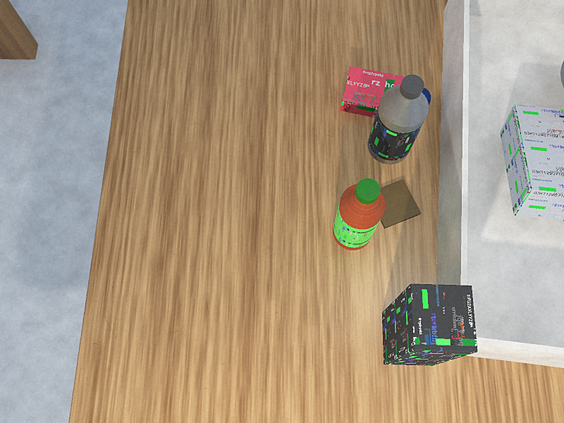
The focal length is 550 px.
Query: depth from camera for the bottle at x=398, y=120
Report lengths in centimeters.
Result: about 75.7 centimetres
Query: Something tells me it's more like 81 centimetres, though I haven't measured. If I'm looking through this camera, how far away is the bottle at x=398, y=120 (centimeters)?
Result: about 75.7 centimetres
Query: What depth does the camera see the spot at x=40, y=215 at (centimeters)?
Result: about 175.7 centimetres
